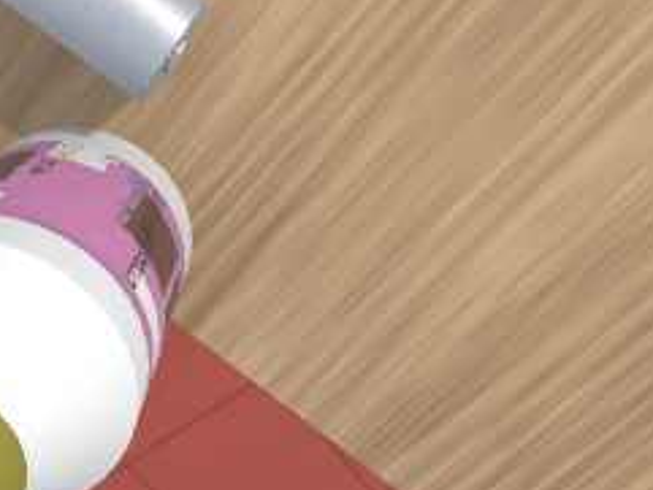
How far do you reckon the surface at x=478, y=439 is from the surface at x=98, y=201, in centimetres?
13.5 cm

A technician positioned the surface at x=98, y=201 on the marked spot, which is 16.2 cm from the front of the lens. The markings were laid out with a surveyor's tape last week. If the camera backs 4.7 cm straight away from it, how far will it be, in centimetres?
20.9 cm

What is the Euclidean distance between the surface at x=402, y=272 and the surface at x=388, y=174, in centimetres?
2.7 cm

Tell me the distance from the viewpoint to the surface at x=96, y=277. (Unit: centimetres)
13.8 cm

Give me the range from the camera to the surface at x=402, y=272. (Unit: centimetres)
21.8 cm

